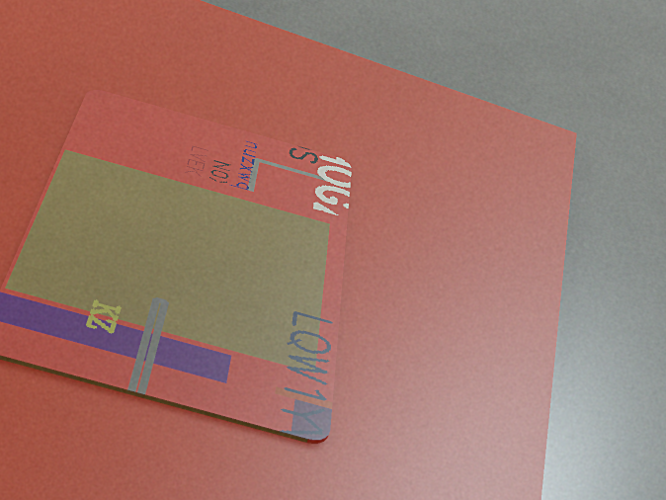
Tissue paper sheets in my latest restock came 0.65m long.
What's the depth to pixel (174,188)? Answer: 0.249m
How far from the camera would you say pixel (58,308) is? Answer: 0.211m
